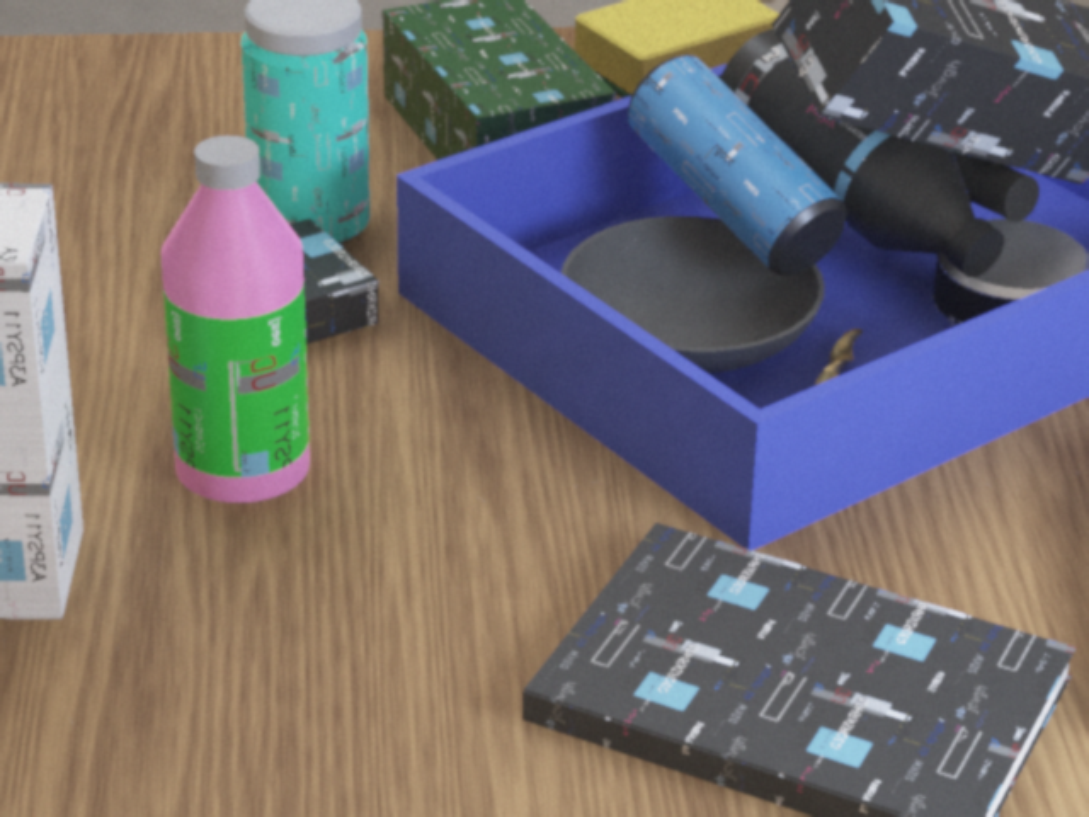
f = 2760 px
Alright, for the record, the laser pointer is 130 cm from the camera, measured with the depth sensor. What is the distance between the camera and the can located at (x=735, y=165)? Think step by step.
Physical size ≈ 14.0 cm
Edge pixels: (645, 75), (825, 255)
Size in pixels = √((825 - 645)² + (255 - 75)²) = 255 px
Distance from the camera = focal length × physical size / size in pixels = 2760 × 14.0 / 255 = 151.5 cm
